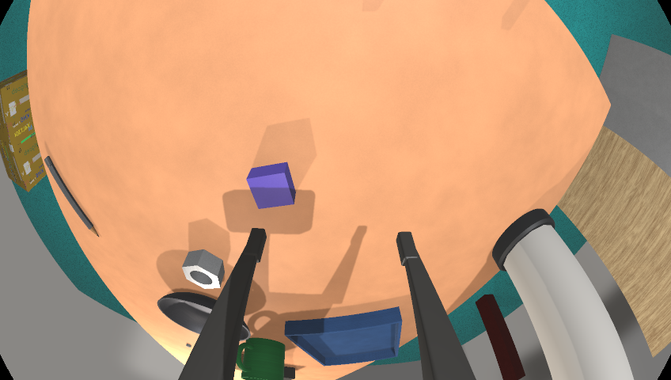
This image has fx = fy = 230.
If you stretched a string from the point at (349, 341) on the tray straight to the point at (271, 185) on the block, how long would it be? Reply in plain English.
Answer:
About 34.7 centimeters.
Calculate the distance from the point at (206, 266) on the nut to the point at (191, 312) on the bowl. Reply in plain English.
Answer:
17.6 centimeters
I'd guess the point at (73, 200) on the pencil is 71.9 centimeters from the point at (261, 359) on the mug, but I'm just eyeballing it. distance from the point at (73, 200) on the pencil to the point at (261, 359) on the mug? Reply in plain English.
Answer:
I get 36.8 centimeters.
